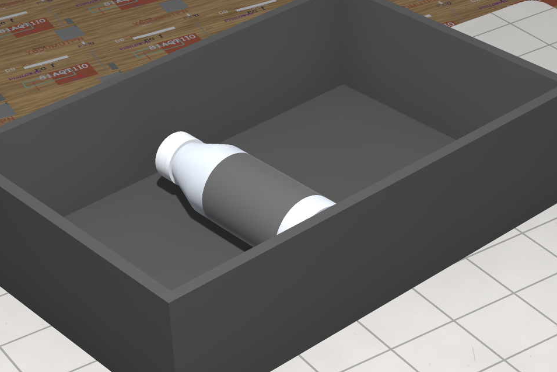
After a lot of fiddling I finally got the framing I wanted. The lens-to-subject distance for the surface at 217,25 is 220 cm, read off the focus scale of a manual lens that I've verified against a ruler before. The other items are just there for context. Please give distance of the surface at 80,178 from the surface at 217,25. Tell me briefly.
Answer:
I get 145.6 cm.
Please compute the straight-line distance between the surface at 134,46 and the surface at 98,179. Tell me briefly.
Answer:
Straight line: 140.6 cm.
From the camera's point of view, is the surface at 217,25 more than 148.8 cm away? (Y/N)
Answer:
Y
